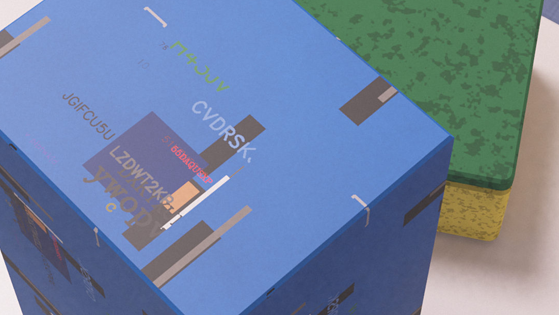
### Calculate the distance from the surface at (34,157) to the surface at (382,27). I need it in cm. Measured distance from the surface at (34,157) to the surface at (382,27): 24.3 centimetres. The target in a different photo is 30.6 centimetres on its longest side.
It comes to 24.3 centimetres.

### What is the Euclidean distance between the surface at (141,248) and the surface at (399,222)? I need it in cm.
7.1 centimetres

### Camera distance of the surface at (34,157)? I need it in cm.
It's 37.4 centimetres away.

